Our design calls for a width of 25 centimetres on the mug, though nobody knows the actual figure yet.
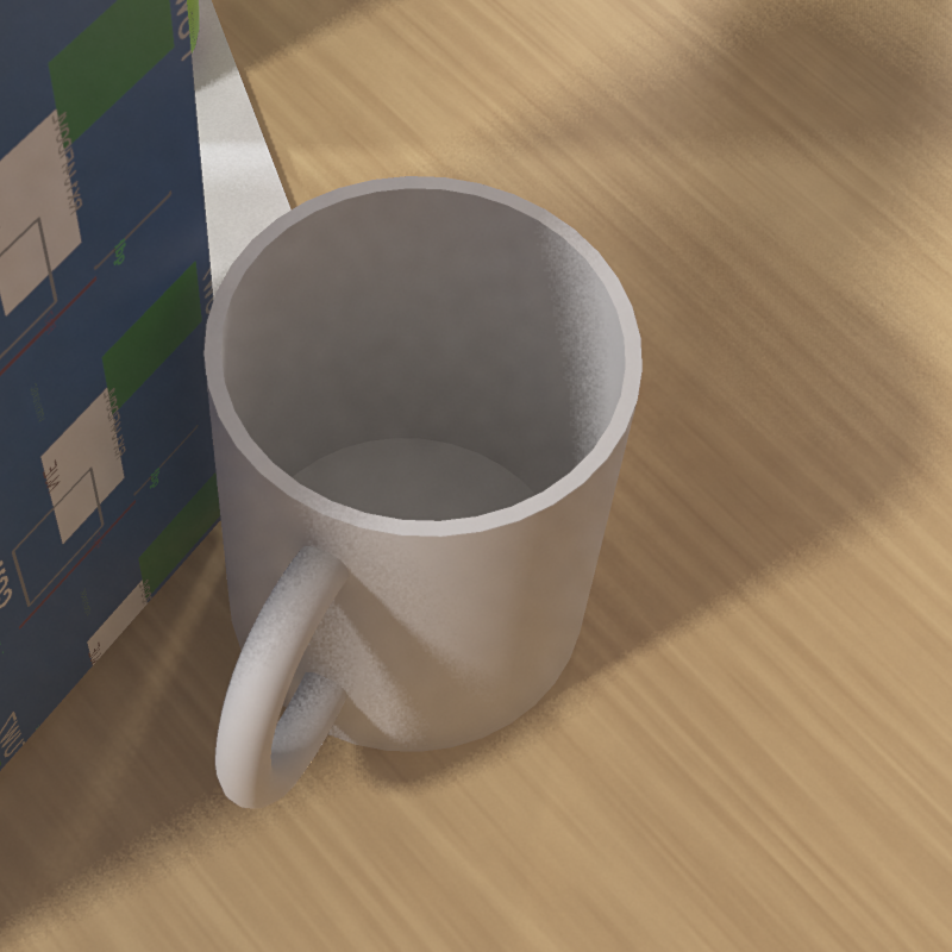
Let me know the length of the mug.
My estimate is 11.9 centimetres.
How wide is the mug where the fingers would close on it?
7.3 centimetres, roughly.
